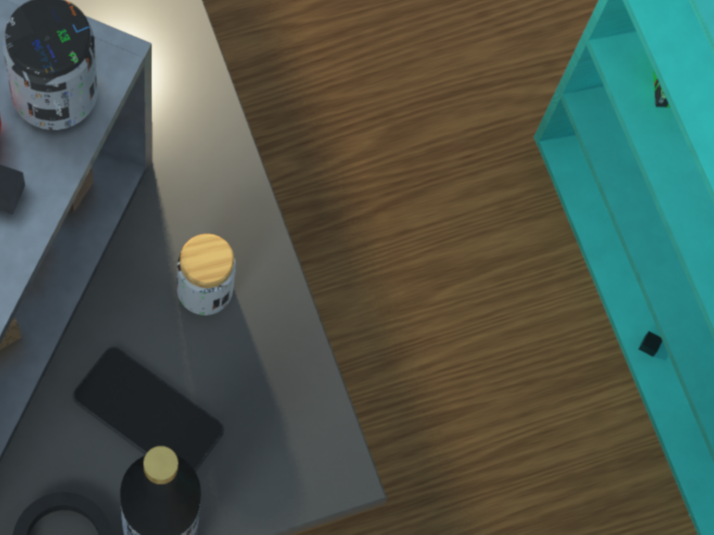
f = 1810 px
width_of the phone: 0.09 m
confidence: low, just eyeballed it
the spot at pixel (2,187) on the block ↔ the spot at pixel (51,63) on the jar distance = 0.13 m
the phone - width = 0.07 m
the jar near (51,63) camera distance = 1.61 m
